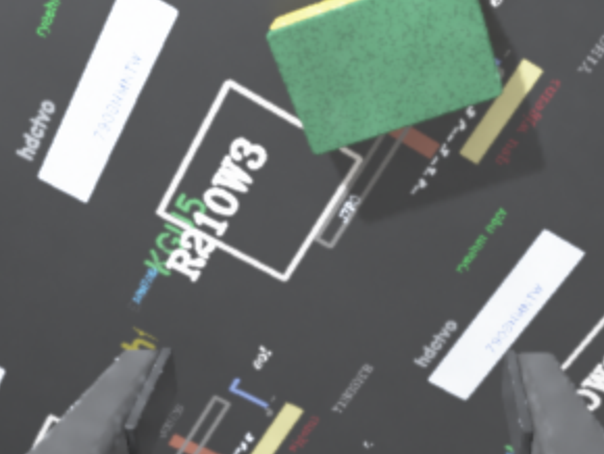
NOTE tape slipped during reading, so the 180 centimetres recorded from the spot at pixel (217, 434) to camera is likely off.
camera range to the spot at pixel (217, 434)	48.4 centimetres.
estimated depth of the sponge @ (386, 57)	35.6 centimetres.
